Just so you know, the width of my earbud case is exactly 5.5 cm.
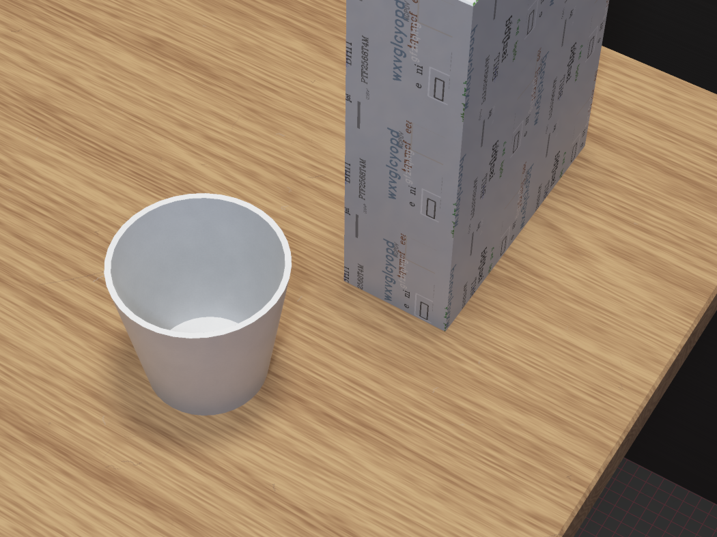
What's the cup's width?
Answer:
around 8.2 cm
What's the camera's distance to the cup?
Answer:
around 87.1 cm
